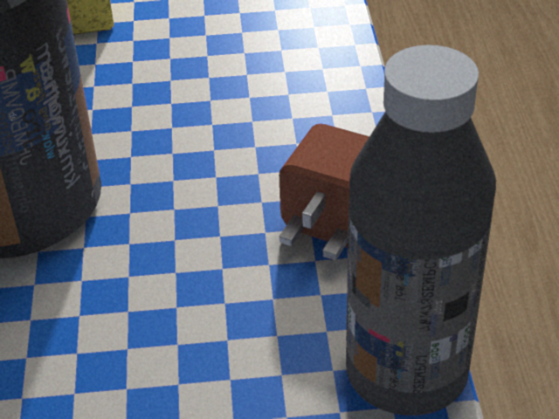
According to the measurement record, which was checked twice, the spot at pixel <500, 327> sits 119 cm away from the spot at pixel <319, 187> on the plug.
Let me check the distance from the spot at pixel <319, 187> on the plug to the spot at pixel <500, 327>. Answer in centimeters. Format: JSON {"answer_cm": 119}
